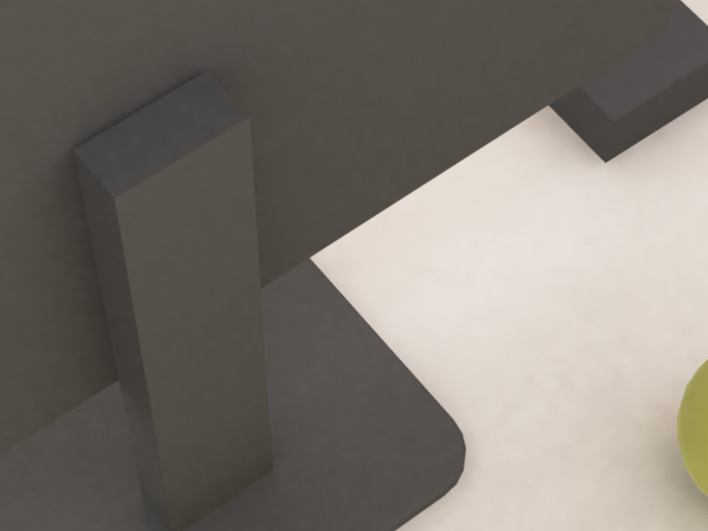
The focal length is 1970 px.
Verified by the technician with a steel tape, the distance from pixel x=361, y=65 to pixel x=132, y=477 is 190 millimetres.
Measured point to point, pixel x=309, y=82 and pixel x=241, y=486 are 177 millimetres apart.
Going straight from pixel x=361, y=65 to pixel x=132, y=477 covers 190 millimetres.
